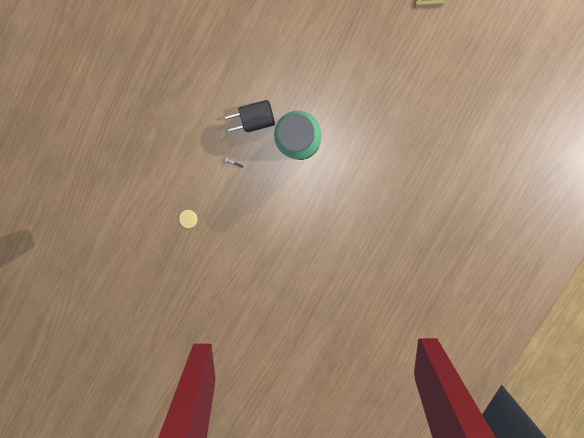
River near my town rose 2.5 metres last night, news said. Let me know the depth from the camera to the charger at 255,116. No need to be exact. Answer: 0.45 metres
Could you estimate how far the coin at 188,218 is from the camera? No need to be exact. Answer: 0.49 metres
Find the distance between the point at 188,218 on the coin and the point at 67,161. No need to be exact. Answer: 0.14 metres
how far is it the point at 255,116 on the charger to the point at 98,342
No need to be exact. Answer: 0.31 metres
